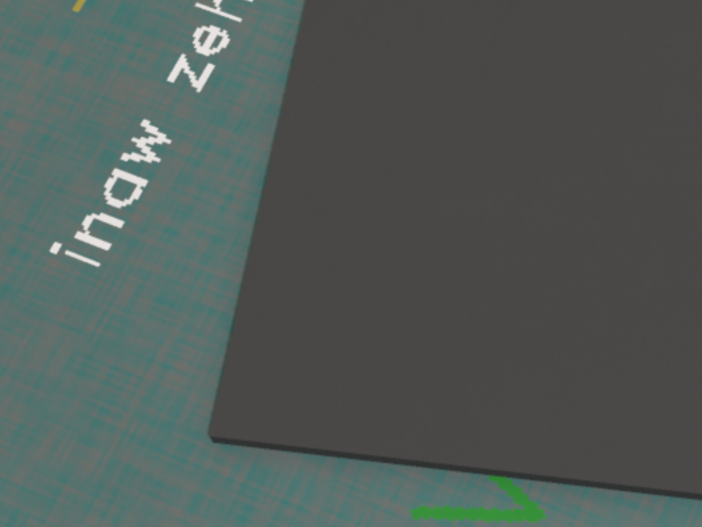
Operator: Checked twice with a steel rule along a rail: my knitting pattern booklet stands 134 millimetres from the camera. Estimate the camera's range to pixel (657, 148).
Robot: About 373 millimetres from the camera.
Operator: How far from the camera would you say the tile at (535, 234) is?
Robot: 368 millimetres from the camera.
